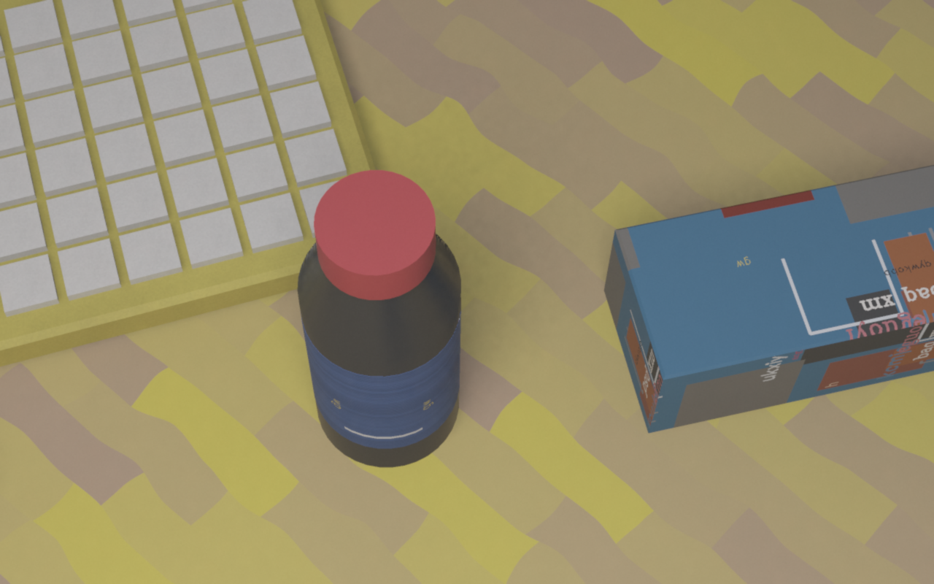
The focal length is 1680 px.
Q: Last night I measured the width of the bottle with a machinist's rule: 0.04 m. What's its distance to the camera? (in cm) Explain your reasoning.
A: Real size ≈ 4.0 cm (given)
Edges: (301, 319), (460, 319)
Apparent size = 460 - 301 = 159 px
Depth = focal length × real size / apparent size = 1680 × 4.0 / 159 = 42.3 cm
